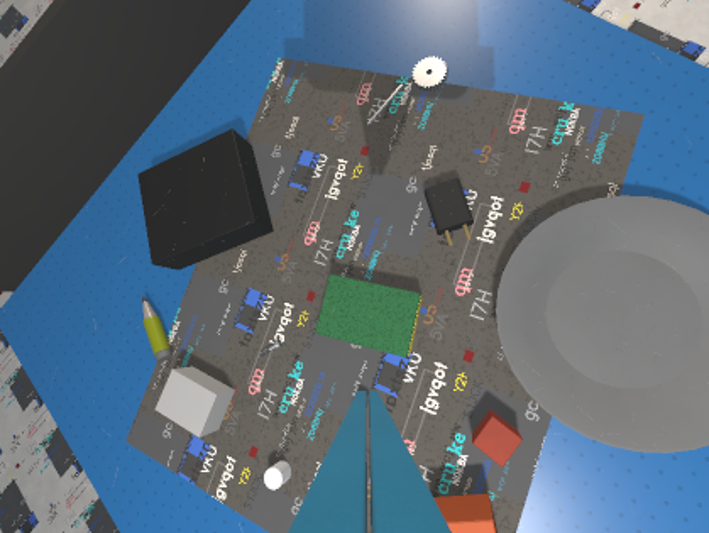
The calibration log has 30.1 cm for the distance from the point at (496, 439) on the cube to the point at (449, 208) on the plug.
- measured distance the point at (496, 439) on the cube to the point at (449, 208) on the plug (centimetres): 30.1
